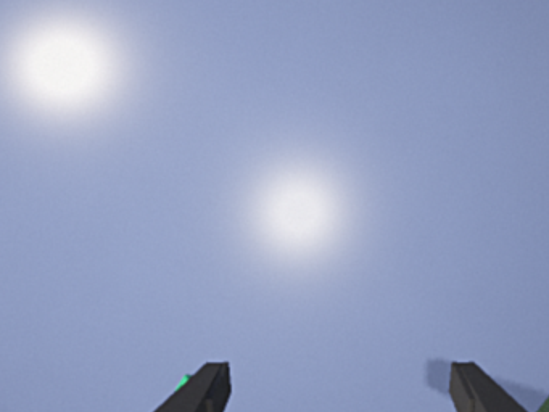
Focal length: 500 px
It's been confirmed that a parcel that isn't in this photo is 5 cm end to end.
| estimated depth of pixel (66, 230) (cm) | 27 |
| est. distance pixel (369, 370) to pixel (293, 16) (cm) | 19 |
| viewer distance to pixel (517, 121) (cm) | 22 |
